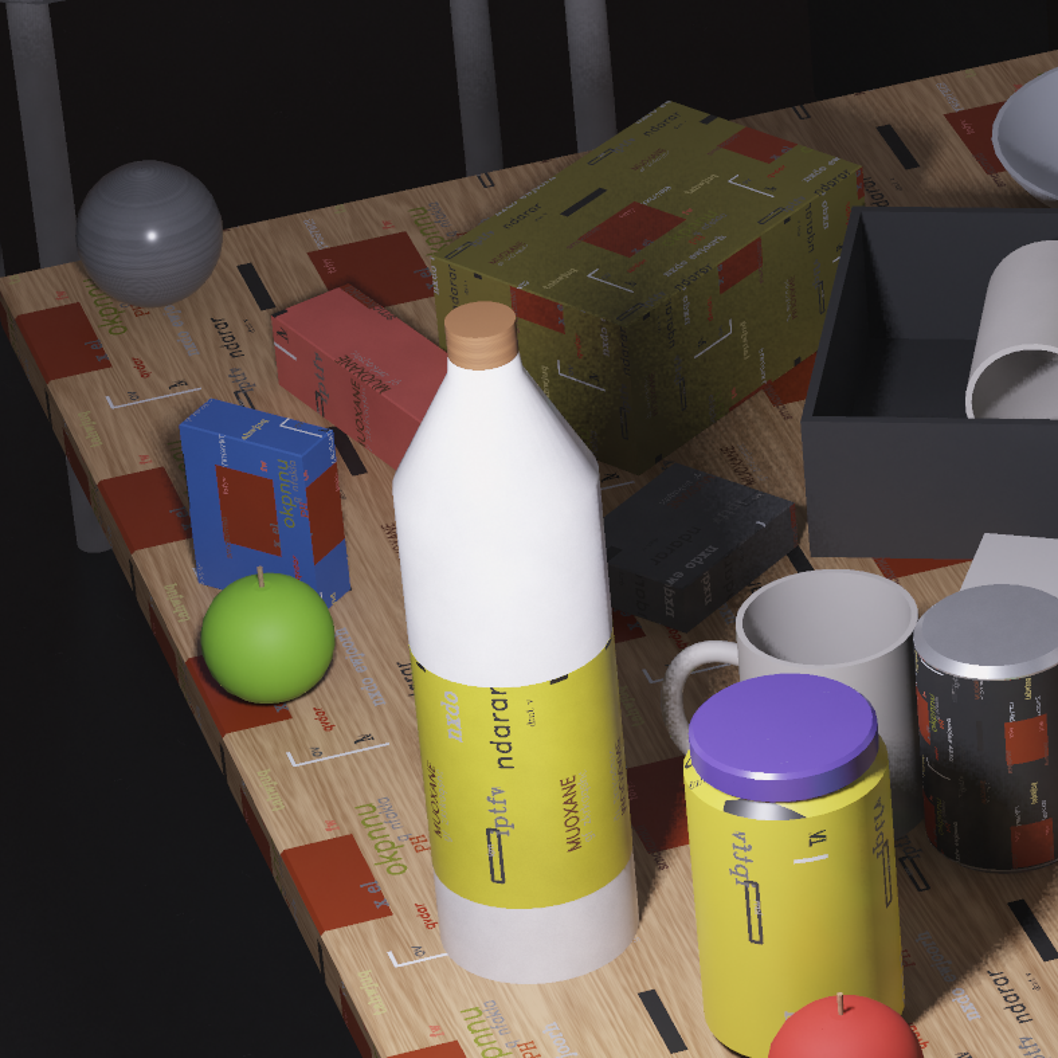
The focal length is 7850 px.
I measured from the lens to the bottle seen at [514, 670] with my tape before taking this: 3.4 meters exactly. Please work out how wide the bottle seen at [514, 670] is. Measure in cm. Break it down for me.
Distance ≈ 340.0 cm (given)
Opposite edges: (409, 653), (612, 631)
Size in the image = √((612 - 409)² + (653 - 631)²) = 204 px
Physical size = distance × size in the image / focal length = 340.0 × 204 / 7850 = 8.8 cm
